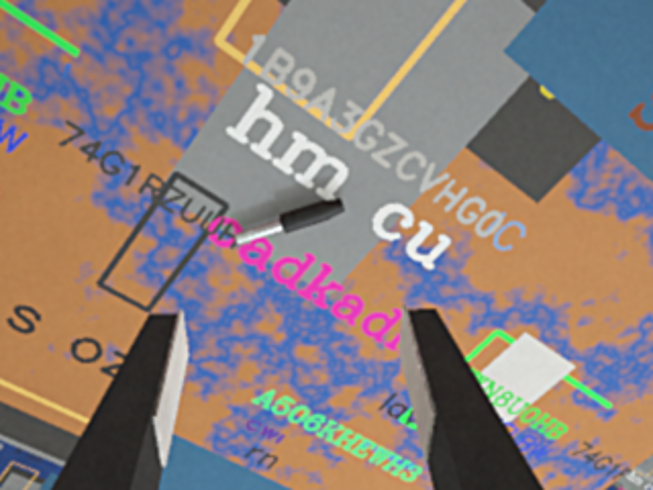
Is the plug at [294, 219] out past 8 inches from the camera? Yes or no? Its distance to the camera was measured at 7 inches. No
